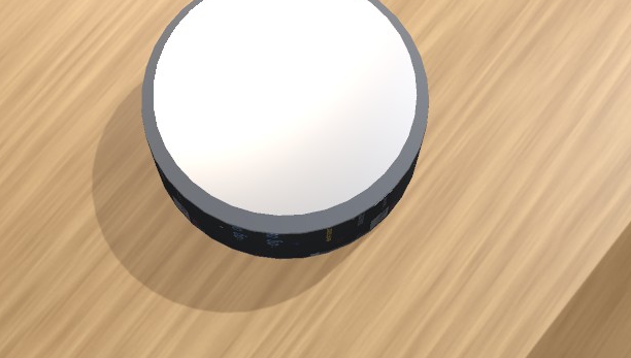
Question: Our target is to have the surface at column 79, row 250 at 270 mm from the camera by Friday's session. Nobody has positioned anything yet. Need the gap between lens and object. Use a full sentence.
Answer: The distance between the lens and the surface at column 79, row 250 is 349 mm.

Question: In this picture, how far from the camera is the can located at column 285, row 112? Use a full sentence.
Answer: The distance from the camera to the can located at column 285, row 112 is 328 mm.

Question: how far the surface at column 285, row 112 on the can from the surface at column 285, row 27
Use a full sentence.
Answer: A straight line from the surface at column 285, row 112 on the can to the surface at column 285, row 27 would be 28 mm long.

